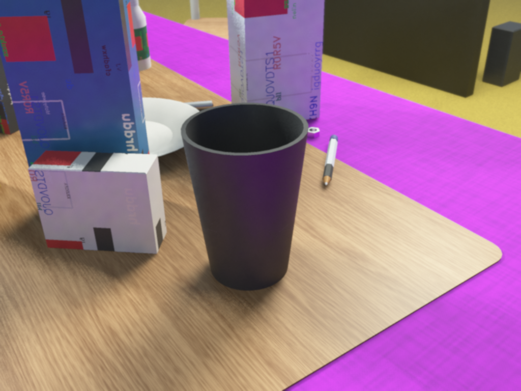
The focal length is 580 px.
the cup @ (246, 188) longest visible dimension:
0.13m
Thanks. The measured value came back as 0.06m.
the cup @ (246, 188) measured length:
0.06m
